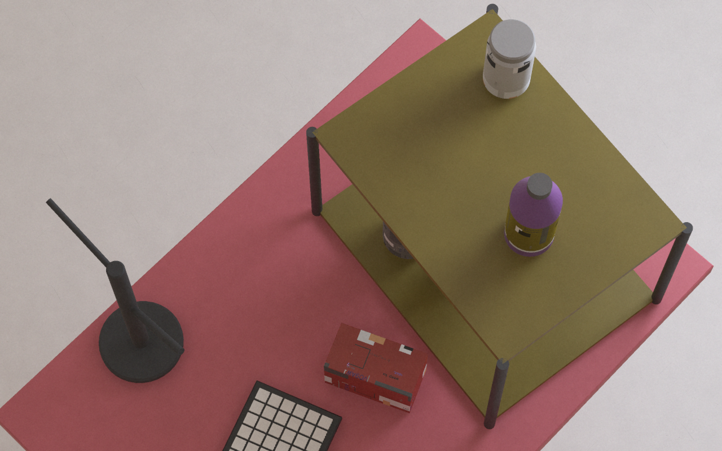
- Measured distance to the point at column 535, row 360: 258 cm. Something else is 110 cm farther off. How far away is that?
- Going by the figure you gave, it's 368 cm.
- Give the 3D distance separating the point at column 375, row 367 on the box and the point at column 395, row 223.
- Straight line: 24 cm.
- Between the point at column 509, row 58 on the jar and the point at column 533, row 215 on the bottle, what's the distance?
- I get 22 cm.
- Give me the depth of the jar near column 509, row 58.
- 234 cm from the camera.
